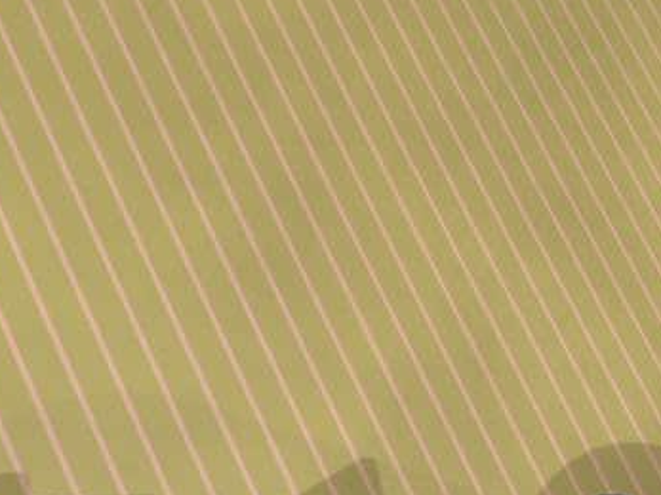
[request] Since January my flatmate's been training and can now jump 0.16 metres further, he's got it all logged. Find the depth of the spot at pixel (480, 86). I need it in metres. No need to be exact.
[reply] About 0.28 metres
